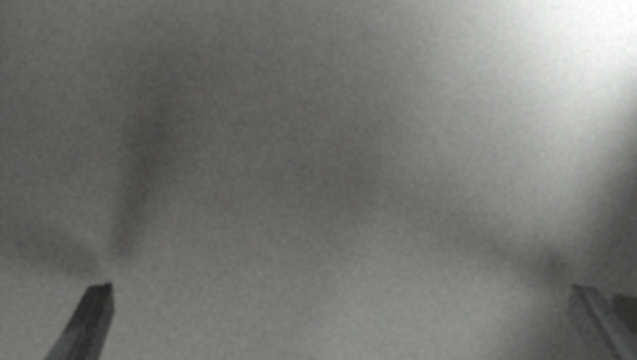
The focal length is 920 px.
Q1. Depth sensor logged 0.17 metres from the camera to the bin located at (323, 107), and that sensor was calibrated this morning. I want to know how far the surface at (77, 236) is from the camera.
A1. Around 0.181 metres

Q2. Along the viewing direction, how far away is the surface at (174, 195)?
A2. Around 0.177 metres

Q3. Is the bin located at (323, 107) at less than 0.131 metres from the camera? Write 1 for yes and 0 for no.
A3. 0

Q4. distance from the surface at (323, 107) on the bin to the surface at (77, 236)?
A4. Around 0.056 metres

